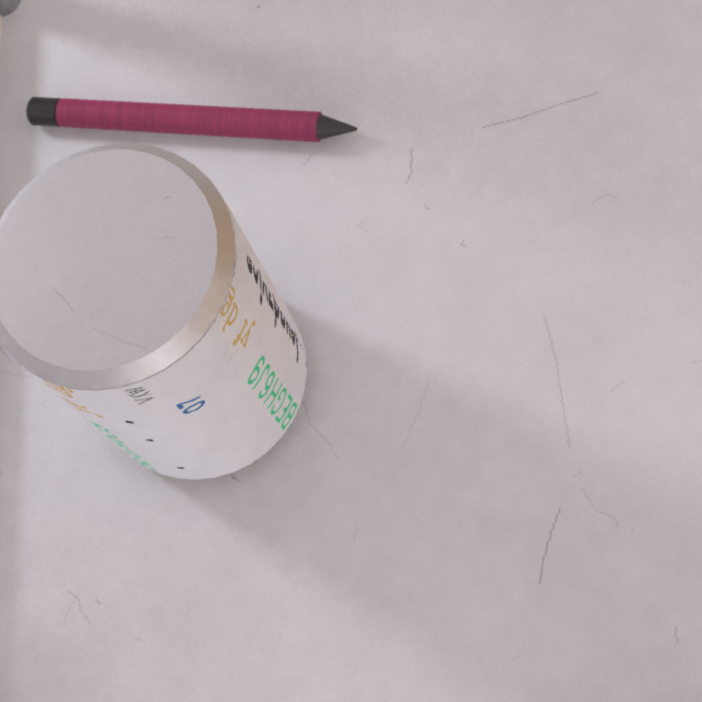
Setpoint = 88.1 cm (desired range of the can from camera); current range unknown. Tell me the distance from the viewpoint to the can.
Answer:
36.7 cm.
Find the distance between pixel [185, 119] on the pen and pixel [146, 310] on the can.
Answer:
15.3 cm.
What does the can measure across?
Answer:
7.1 cm.
